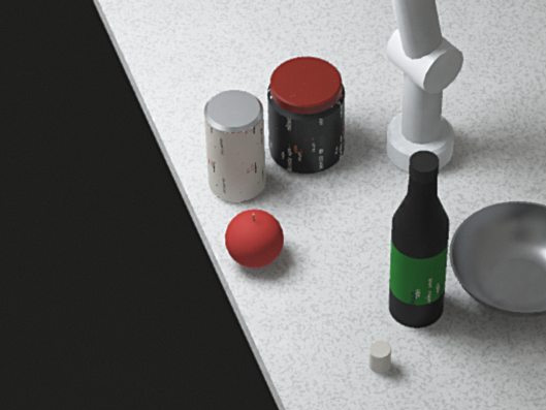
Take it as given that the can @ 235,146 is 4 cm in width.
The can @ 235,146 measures 4 cm across.
